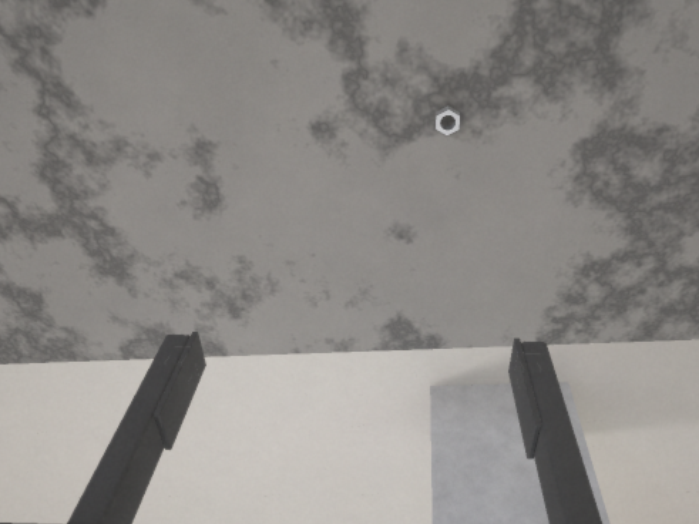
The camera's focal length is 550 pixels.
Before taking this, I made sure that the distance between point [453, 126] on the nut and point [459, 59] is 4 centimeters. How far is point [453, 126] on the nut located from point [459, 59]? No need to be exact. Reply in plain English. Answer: It comes to 4 centimeters.
